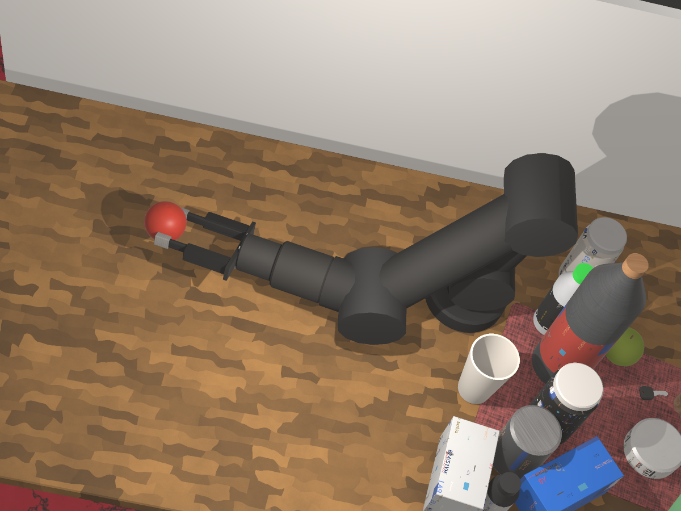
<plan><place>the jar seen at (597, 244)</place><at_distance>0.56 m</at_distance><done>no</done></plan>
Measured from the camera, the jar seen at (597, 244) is 1.73 m away.
